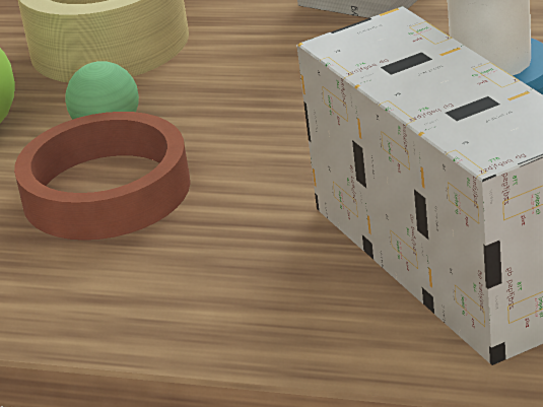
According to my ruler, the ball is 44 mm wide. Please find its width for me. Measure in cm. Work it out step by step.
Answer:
Physical span: about 4.4 cm (from the question)
So the width is 4.4 cm.
